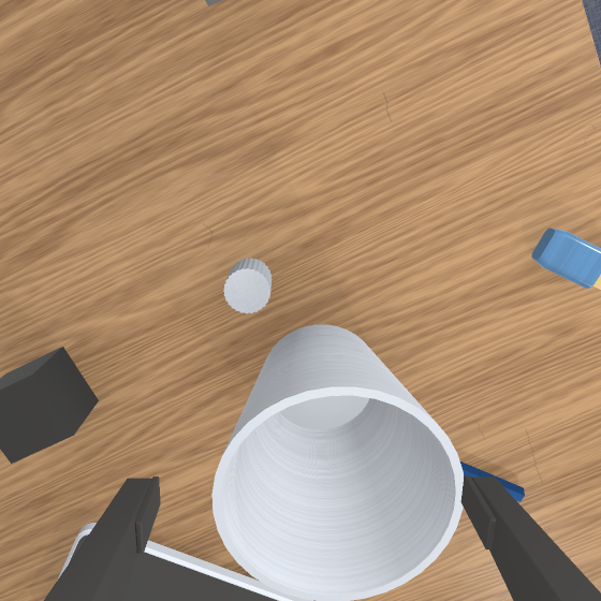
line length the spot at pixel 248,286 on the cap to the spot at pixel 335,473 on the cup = 94 millimetres
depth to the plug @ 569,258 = 236 millimetres
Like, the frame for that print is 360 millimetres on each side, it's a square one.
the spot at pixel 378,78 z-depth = 222 millimetres
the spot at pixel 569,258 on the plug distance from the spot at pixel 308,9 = 157 millimetres
